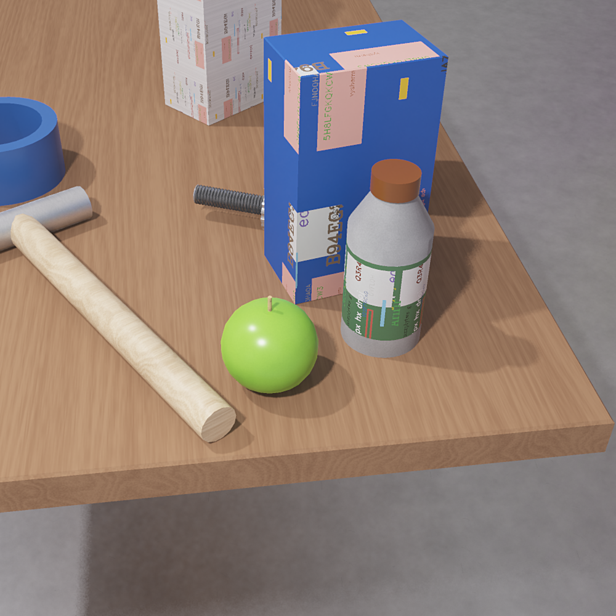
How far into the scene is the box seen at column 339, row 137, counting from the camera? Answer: 56 centimetres
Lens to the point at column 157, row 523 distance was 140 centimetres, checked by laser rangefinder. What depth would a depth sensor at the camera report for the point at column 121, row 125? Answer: 91 centimetres
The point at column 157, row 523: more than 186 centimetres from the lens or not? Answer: No
